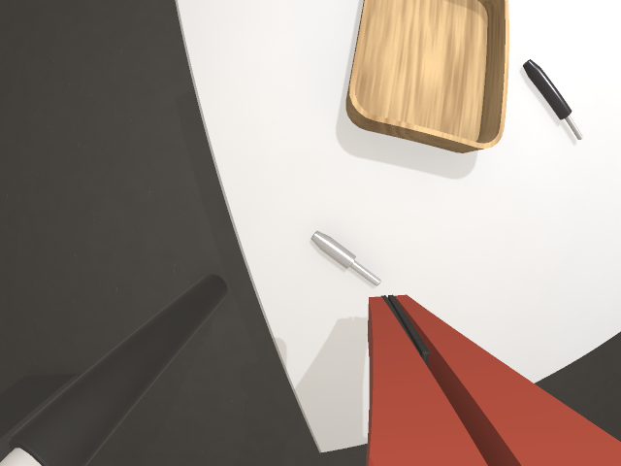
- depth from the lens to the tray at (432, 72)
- 13.9 centimetres
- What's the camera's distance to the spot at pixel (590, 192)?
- 14.5 centimetres
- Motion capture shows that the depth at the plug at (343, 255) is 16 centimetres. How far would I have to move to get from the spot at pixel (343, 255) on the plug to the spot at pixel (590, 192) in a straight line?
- 17.7 centimetres
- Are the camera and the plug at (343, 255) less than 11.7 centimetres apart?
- no
